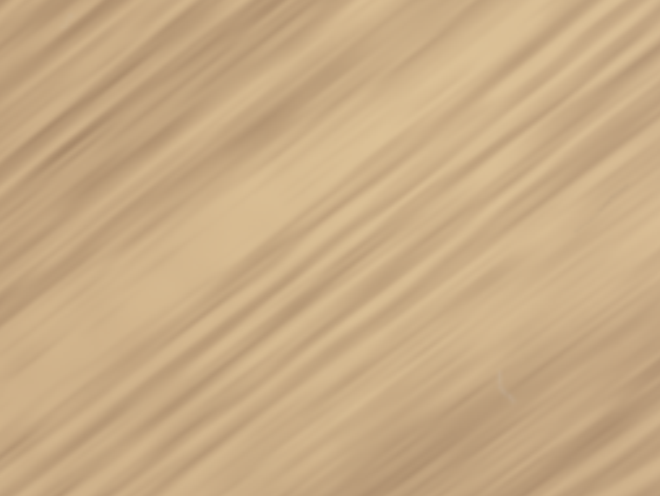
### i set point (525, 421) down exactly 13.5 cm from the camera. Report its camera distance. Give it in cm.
It's 13.5 cm.

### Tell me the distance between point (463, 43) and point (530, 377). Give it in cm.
Straight line: 4.4 cm.

